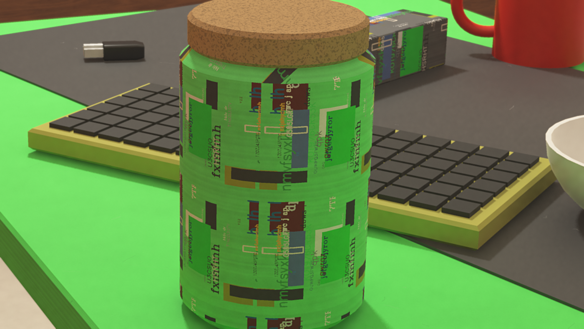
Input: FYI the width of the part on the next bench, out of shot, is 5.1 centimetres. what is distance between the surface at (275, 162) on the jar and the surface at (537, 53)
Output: Roughly 53.5 centimetres.
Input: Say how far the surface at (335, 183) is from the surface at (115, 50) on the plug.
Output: Roughly 49.4 centimetres.
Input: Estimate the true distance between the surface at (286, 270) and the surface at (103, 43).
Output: Roughly 50.1 centimetres.
